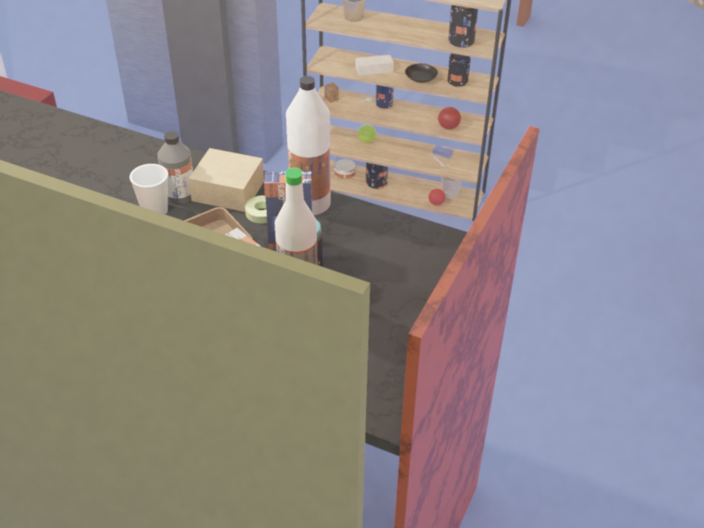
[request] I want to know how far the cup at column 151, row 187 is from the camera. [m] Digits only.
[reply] 1.95
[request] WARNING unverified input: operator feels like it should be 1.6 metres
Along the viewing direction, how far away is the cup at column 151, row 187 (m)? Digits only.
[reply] 1.95
